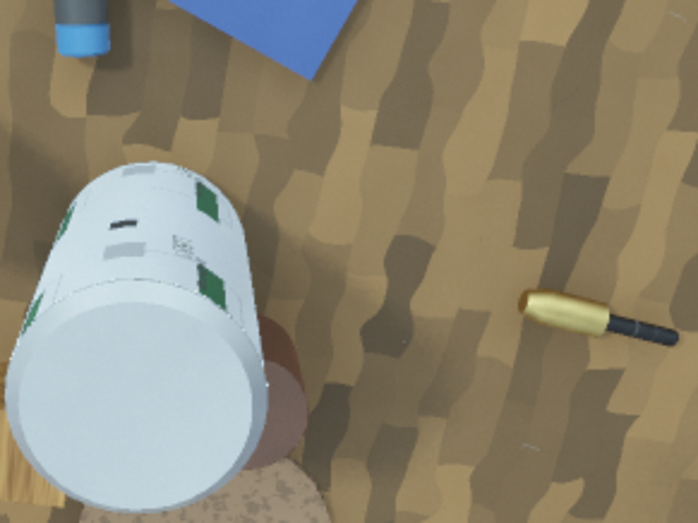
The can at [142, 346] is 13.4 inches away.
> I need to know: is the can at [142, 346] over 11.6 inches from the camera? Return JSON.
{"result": true}
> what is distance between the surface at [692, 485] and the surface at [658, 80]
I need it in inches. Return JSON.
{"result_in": 9}
